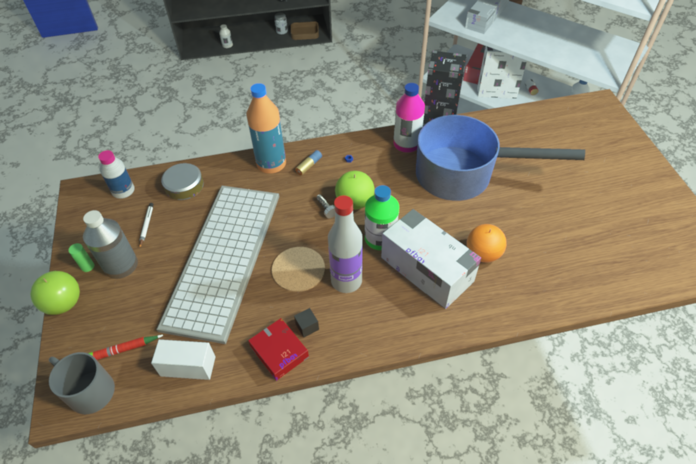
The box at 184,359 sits 938 millimetres from the camera.
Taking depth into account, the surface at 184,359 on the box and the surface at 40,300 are 298 millimetres apart.
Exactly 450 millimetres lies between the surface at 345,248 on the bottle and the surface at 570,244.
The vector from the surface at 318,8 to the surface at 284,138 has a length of 911 millimetres.
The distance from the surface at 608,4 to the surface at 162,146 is 1680 millimetres.
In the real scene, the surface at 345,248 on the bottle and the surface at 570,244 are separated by 450 millimetres, point to point.
